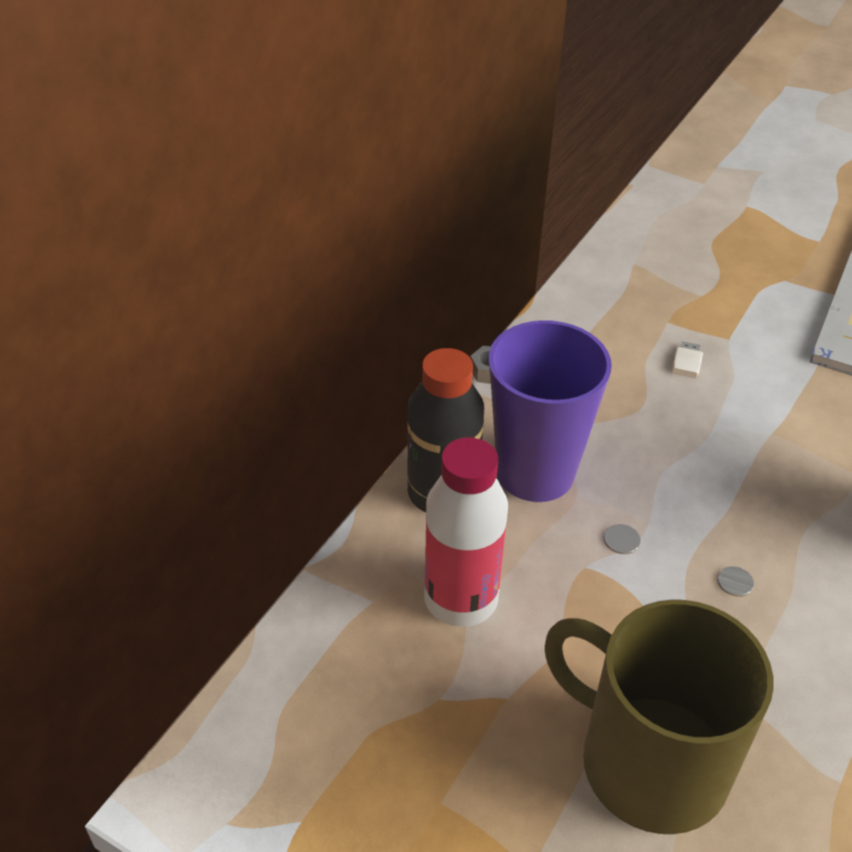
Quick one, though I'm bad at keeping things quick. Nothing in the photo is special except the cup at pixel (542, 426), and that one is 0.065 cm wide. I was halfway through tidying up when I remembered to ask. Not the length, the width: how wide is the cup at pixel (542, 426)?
That 0.065 cm doesn't fit this picture. I'd estimate 0.065 m.
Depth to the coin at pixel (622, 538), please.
0.724 m, roughly.
